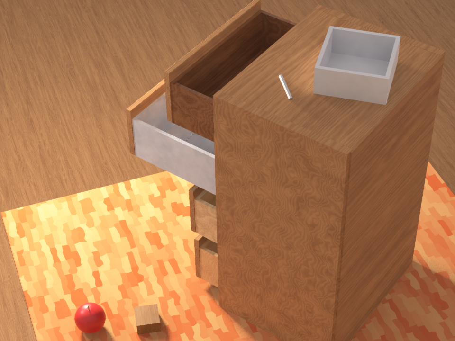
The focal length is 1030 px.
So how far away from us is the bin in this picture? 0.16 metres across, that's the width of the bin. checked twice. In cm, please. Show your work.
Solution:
True size ≈ 16.0 cm (as stated)
Endpoints: (318, 58), (395, 70)
Size in the image = √((395 - 318)² + (70 - 58)²) = 78 px
Depth = focal length · true size / size in the image = 1030 · 16.0 / 78 = 211.3 cm
